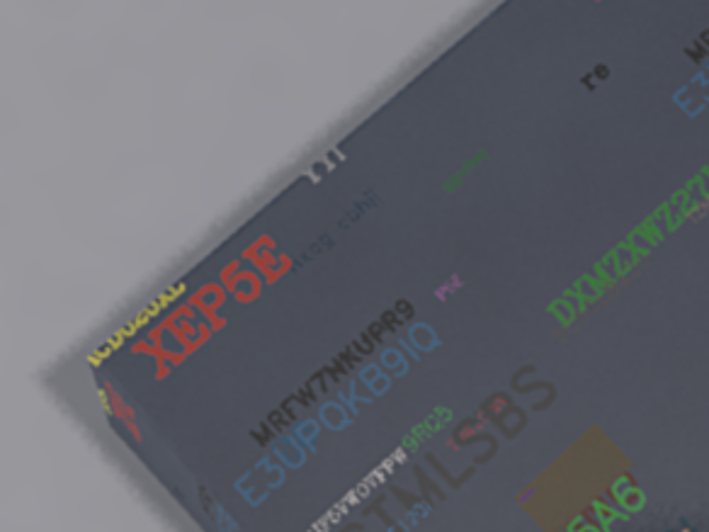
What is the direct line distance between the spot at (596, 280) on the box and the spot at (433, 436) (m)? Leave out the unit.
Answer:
0.03
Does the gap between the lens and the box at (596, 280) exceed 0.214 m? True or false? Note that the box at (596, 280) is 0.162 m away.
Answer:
False
